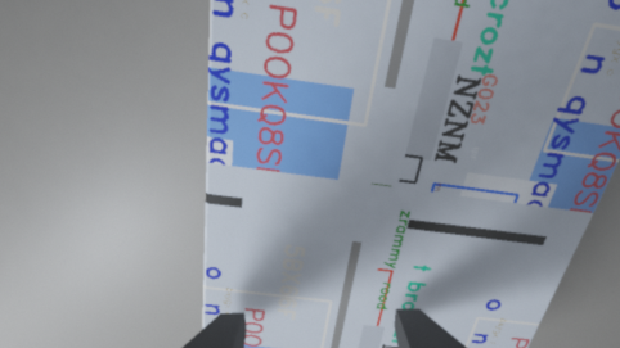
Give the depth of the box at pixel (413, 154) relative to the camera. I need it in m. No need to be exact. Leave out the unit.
0.1
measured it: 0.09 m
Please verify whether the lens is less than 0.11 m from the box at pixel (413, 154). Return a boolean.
true
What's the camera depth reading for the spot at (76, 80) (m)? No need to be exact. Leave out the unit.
0.15
